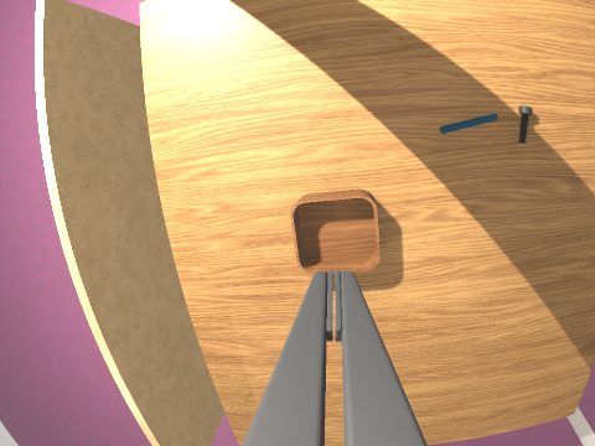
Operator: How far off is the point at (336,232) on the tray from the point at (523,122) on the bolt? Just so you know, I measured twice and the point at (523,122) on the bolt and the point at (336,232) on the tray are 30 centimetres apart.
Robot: 30 centimetres
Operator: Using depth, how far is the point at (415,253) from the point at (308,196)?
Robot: It comes to 17.1 centimetres.
